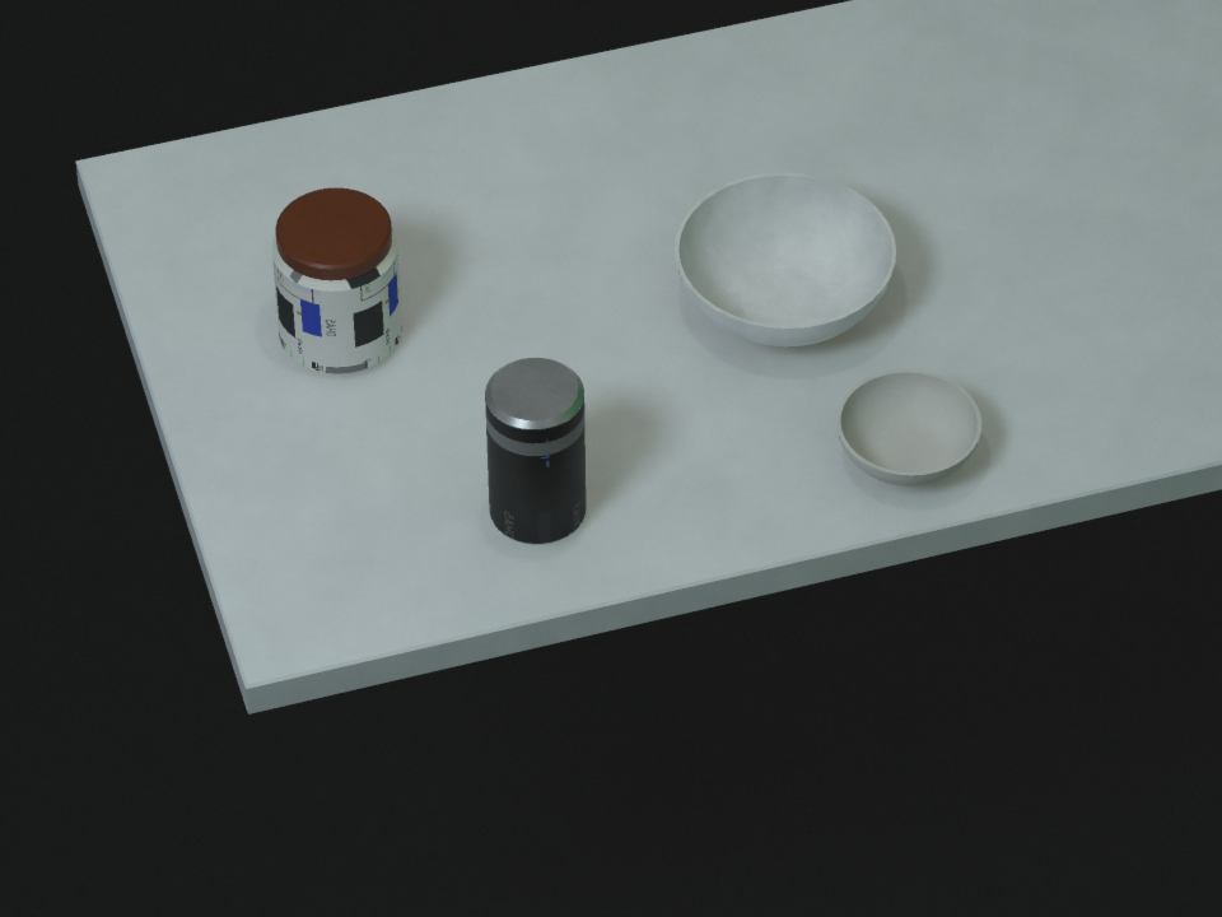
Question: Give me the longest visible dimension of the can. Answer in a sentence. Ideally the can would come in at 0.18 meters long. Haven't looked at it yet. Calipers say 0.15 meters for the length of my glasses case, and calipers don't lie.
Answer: My estimate is 0.13 meters.

